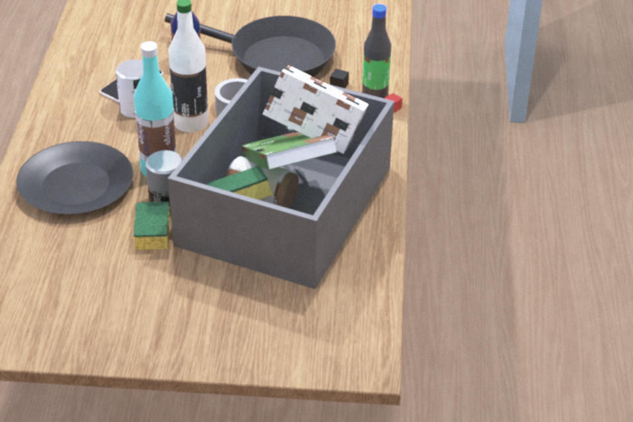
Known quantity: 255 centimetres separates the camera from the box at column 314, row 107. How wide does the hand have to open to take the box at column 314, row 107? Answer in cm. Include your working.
Distance ≈ 255.0 cm (as stated)
Endpoints: (303, 133), (326, 84)
Apparent span = √((326 − 303)² + (133 − 84)²) = 54 px
Focal length ≈ 1320 px
Actual span = distance × apparent span ÷ focal length = 255.0 × 54 ÷ 1320 = 10.4 cm
